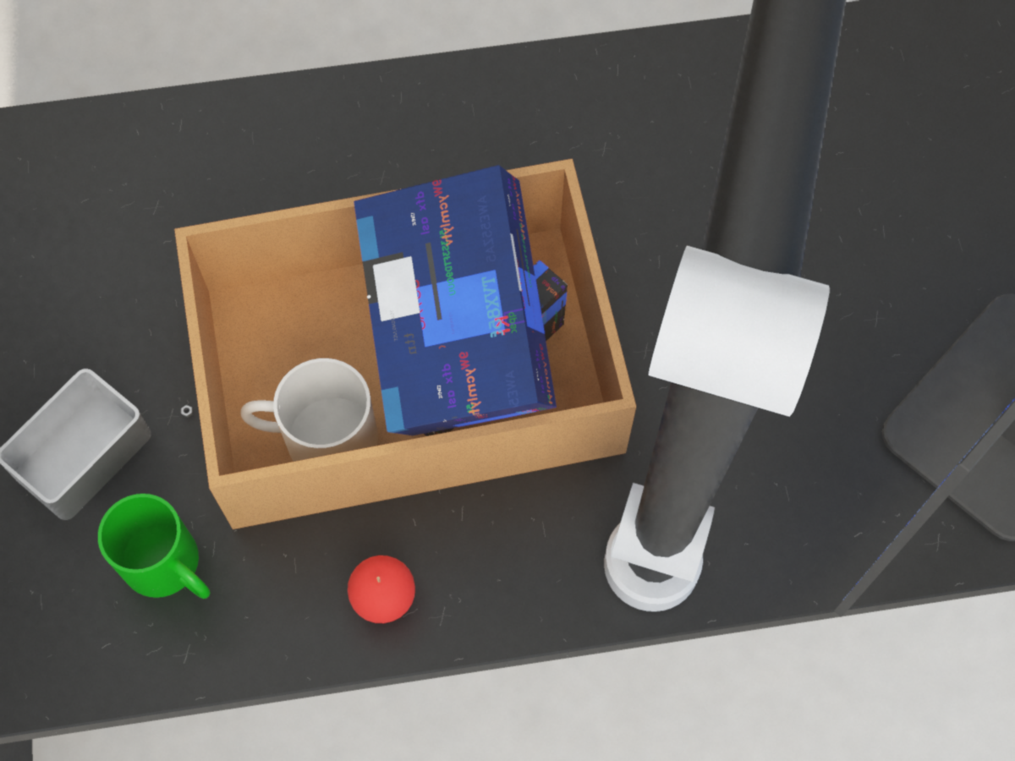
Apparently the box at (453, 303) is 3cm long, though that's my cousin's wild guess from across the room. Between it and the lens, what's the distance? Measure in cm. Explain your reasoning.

True span ≈ 21.6 cm
Opposite edges: (432, 181), (472, 423)
Span in the image = √((472 - 432)² + (423 - 181)²) = 245 px
Focal length ≈ 1480 px
Depth = focal length · true span / span in the image = 1480 · 21.6 / 245 = 130.5 cm
